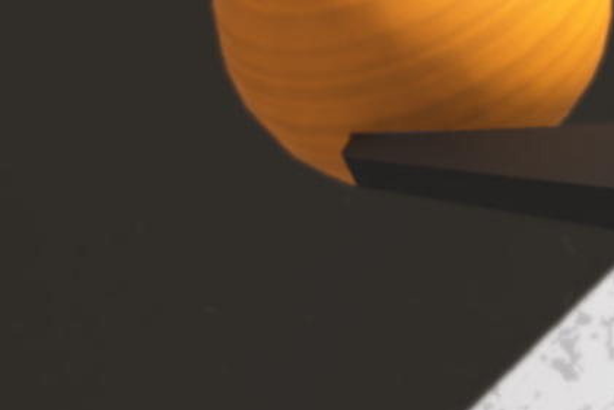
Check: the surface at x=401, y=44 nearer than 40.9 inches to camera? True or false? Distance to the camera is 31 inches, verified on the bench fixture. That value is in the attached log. true
